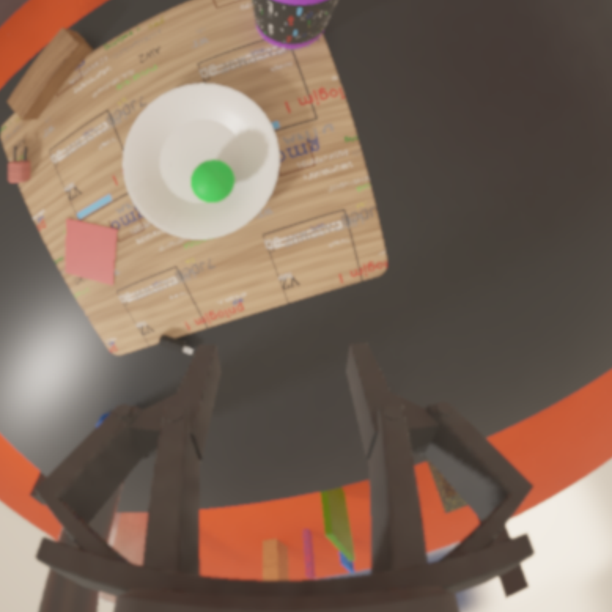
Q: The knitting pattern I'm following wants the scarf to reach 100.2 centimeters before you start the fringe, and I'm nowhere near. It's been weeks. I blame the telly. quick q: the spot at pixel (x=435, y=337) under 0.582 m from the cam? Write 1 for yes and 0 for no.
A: 1
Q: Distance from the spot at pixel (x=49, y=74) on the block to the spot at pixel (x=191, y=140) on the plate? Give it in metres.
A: 0.182 m
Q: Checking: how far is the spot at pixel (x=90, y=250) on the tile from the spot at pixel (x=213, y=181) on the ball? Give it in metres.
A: 0.189 m
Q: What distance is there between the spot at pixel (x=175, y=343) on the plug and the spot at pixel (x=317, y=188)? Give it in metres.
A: 0.252 m
